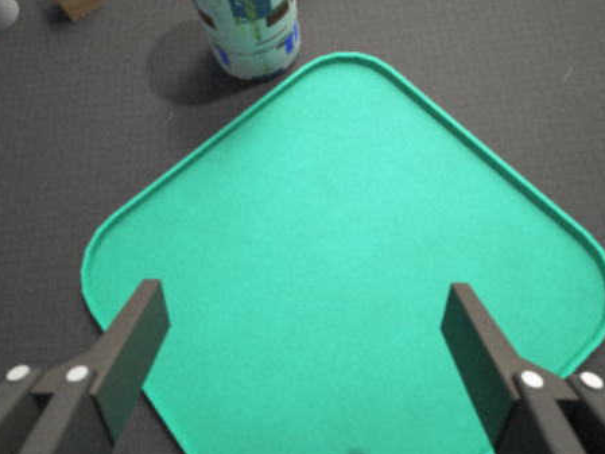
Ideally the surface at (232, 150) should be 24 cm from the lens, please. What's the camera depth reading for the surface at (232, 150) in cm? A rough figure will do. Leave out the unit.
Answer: 30
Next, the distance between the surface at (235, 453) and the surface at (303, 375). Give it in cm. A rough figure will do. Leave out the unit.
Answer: 6
